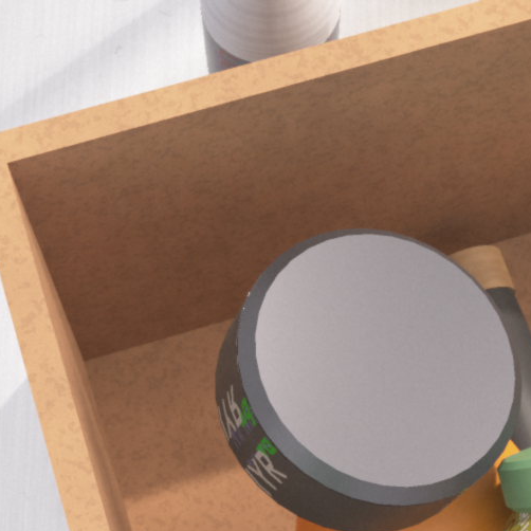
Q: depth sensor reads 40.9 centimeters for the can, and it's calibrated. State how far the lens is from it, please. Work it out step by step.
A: Depth ~ 40.9 cm (your figure)
So the depth is 40.9 cm.
